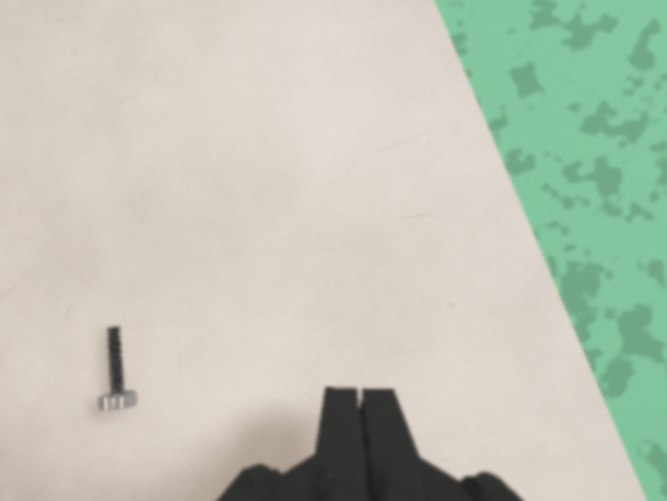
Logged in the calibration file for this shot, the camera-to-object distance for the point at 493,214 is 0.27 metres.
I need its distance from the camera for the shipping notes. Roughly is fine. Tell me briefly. It's 0.27 metres away.
